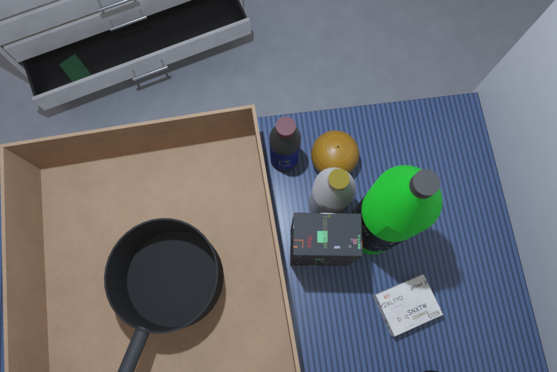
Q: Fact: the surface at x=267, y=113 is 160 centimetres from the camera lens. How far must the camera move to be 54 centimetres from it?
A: 106 centimetres
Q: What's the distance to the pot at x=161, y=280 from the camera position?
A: 77.4 centimetres
